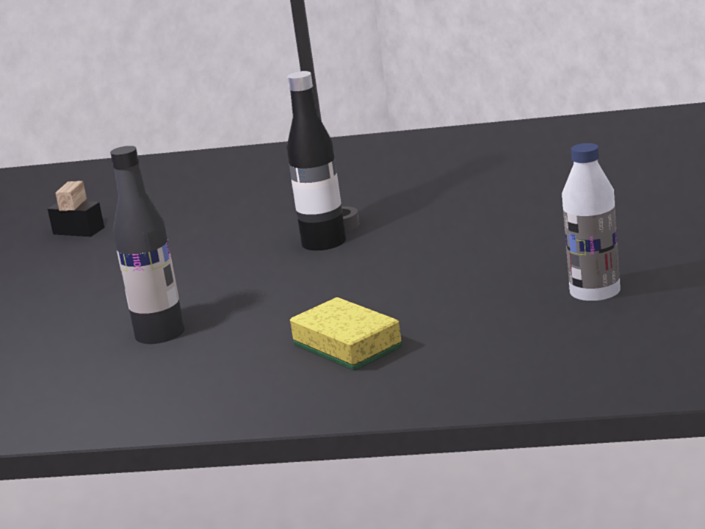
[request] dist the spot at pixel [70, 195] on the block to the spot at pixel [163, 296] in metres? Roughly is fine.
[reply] 0.4
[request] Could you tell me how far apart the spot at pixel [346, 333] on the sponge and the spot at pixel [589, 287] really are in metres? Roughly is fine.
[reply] 0.3
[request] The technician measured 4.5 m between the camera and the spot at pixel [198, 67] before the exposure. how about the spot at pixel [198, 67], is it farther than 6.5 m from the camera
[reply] no
